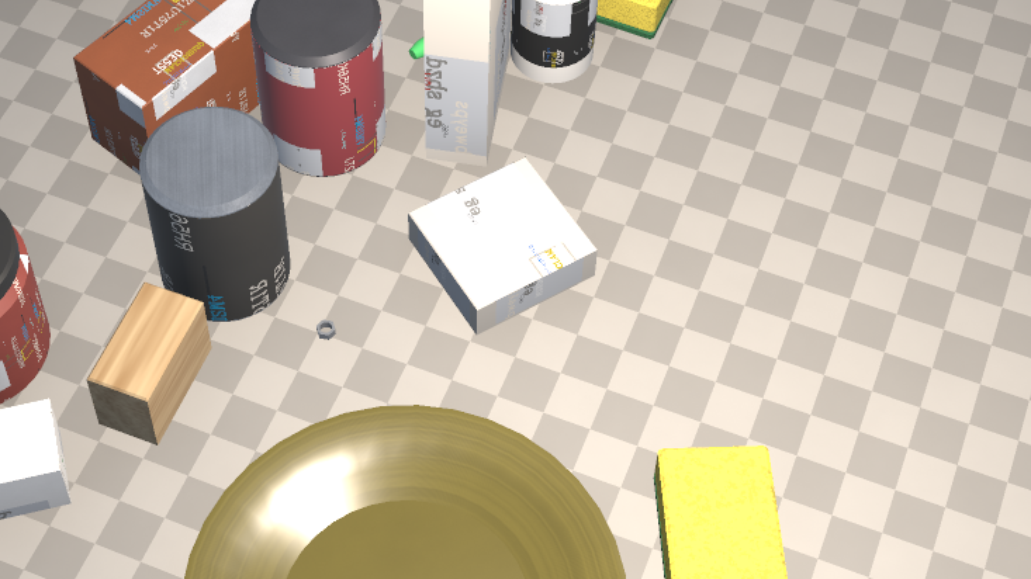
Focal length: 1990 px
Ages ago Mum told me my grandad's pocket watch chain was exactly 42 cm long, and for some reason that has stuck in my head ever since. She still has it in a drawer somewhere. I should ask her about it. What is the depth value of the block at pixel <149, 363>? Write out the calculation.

Physical span: about 8.1 cm
Opposite edges: (113, 428), (186, 296)
Span in the image = sqrt((186 - 113)^2 + (428 - 296)^2) = 151 px
Distance from the camera = focal length * physical span / span in the image = 1990 * 8.1 / 151 = 106.7 cm
